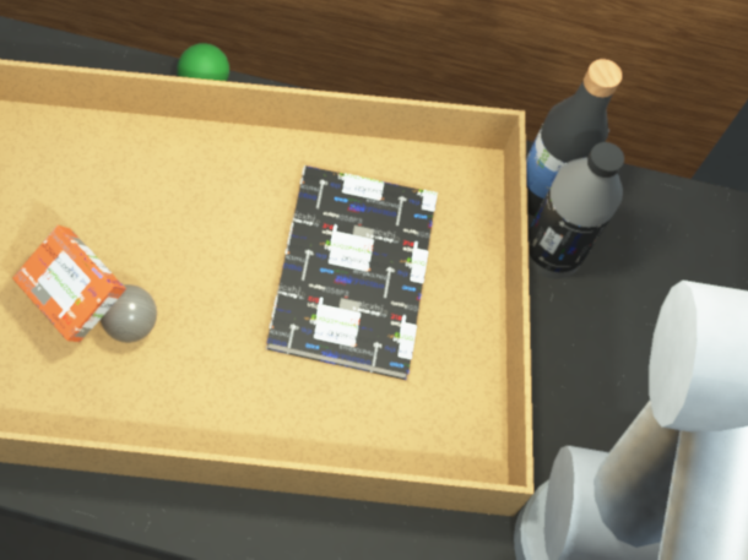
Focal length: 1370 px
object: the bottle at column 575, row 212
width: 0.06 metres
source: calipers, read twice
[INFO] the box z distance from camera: 1.27 metres
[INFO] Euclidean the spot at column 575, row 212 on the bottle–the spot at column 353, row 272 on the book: 0.22 metres
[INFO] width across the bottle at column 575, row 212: 0.06 metres
